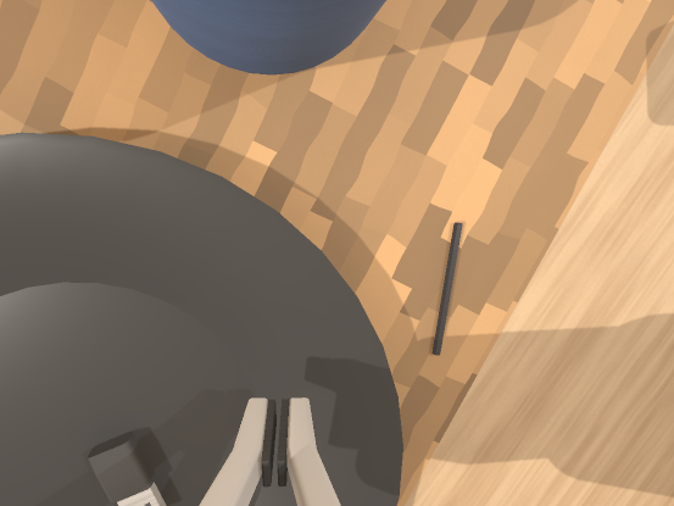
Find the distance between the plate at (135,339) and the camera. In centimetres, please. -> 15.7 centimetres.
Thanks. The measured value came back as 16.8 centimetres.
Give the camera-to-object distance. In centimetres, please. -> 16.8 centimetres.
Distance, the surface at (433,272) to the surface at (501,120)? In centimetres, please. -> 6 centimetres.
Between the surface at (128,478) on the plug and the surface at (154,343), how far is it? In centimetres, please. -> 4.8 centimetres.
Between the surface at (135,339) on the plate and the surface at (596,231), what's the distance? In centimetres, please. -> 17.7 centimetres.
